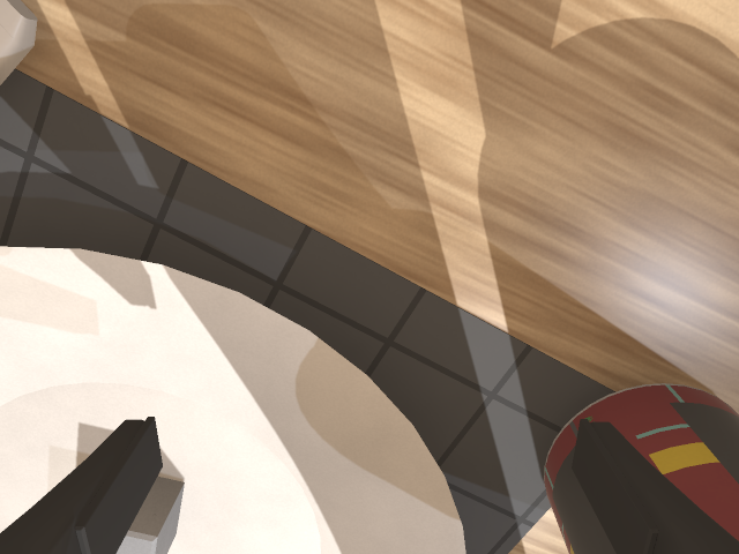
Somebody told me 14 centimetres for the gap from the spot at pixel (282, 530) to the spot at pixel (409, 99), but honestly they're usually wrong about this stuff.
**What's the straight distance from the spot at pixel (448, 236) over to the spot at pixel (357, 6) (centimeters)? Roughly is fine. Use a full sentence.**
A string stretched from the spot at pixel (448, 236) to the spot at pixel (357, 6) would measure 6 centimetres.

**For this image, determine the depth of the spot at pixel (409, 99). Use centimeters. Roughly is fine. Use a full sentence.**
The depth at the spot at pixel (409, 99) is 14 centimetres.

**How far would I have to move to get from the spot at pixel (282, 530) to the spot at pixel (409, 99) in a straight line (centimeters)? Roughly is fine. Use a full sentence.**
The vector from the spot at pixel (282, 530) to the spot at pixel (409, 99) has a length of 15 centimetres.

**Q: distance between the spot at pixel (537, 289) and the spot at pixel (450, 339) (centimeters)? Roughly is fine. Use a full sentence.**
The Euclidean distance from the spot at pixel (537, 289) to the spot at pixel (450, 339) measures 3 centimetres.

